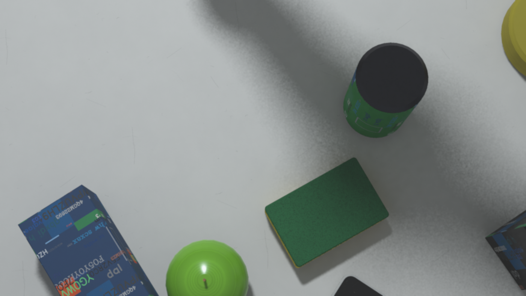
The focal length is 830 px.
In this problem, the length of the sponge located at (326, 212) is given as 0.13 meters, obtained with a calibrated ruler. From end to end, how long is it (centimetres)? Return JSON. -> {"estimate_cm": 13}
